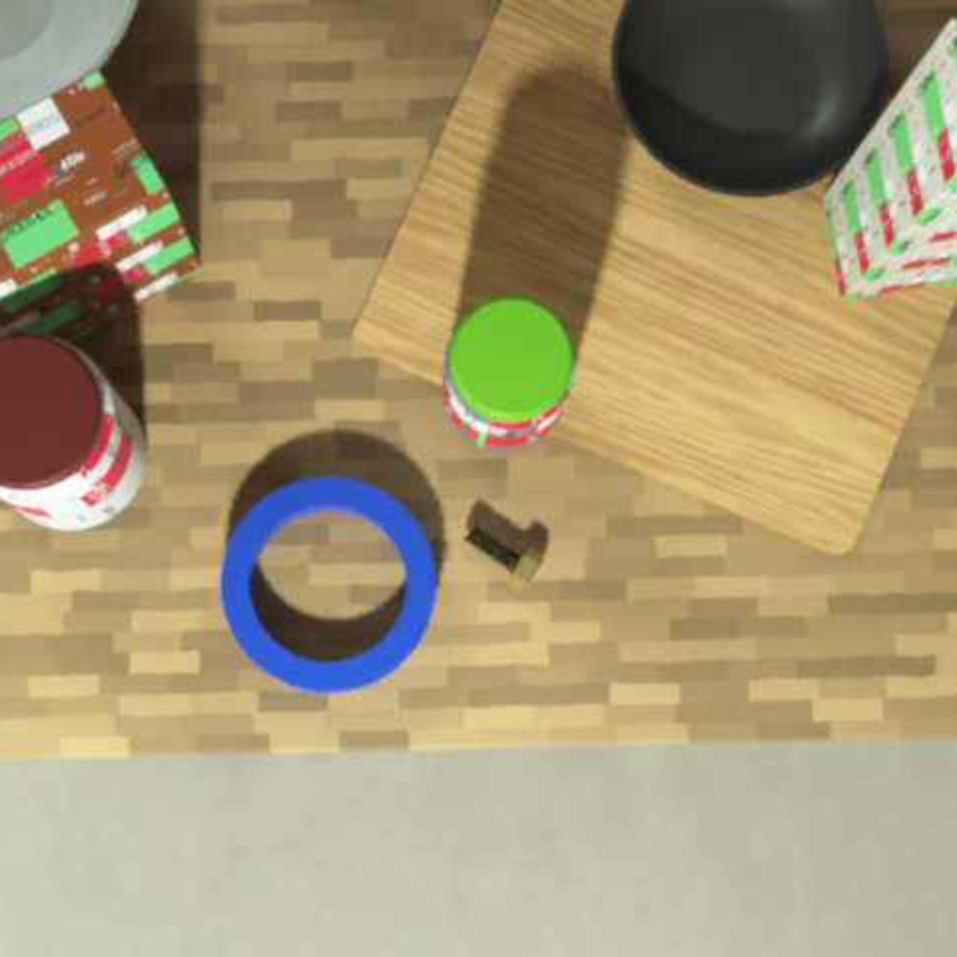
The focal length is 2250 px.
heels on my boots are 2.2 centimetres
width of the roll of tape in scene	10.4 centimetres.
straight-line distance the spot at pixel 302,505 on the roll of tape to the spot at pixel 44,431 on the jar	16.3 centimetres.
